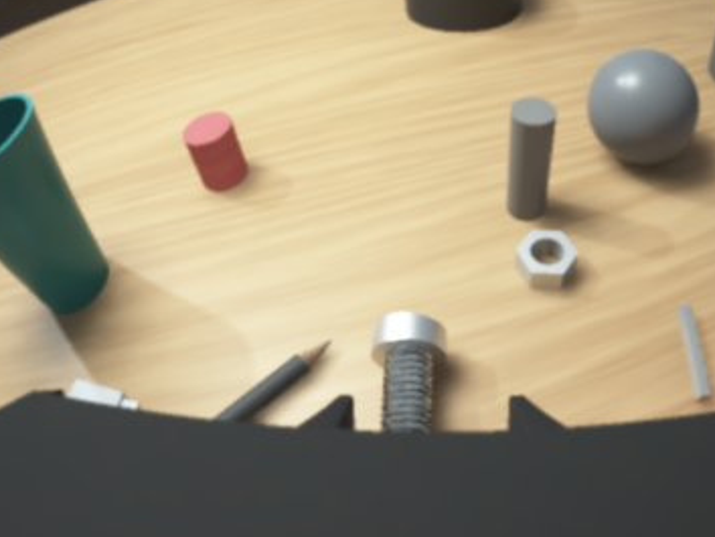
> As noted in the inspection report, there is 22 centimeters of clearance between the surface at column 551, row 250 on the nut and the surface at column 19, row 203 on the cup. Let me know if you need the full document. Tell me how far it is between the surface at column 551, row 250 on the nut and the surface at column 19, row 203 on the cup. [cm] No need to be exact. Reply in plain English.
Based on your figure, 22 centimeters.
